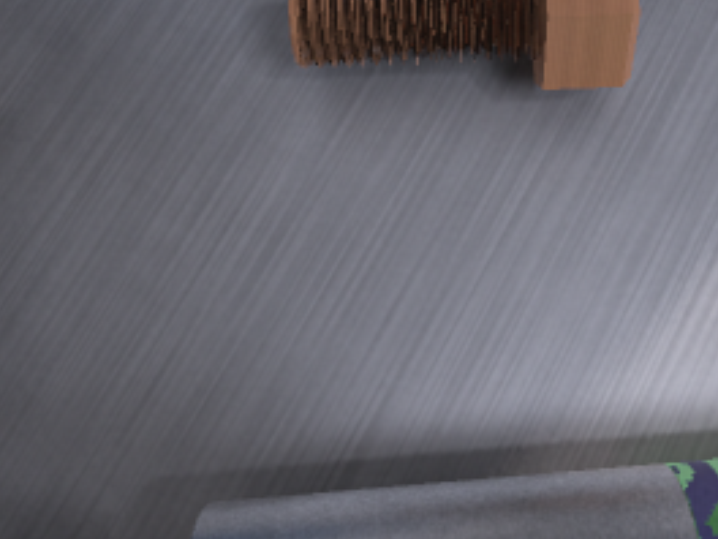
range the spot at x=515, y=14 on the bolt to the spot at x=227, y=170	4 cm.
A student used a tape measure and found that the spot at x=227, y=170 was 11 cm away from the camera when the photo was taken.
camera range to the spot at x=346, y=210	11 cm.
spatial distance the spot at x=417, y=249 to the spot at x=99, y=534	5 cm.
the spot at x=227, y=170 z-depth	11 cm.
